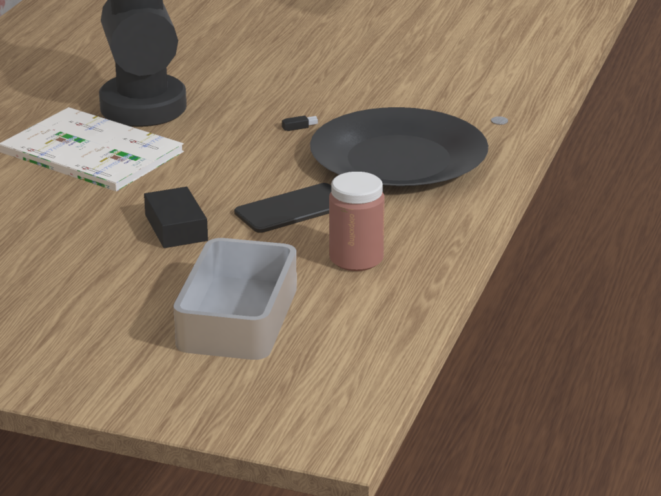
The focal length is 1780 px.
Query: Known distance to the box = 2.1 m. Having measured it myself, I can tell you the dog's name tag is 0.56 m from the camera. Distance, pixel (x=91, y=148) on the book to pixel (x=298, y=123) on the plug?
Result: I get 0.3 m.
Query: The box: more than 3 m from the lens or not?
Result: No.
